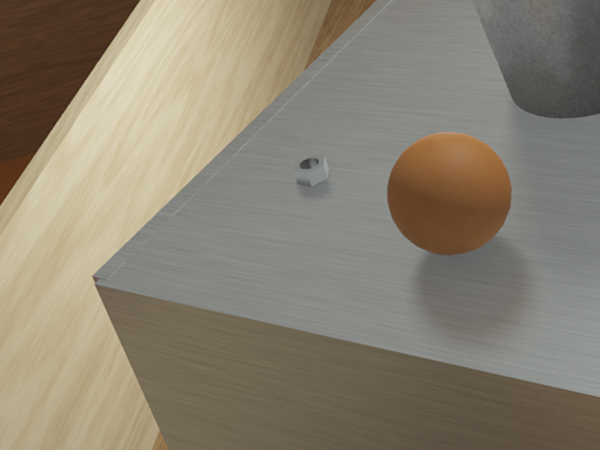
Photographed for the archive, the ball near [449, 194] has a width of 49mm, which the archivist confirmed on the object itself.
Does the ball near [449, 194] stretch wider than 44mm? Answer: yep
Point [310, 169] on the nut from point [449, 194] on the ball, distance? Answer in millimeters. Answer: Straight-line distance, point [310, 169] on the nut to point [449, 194] on the ball: 117mm.
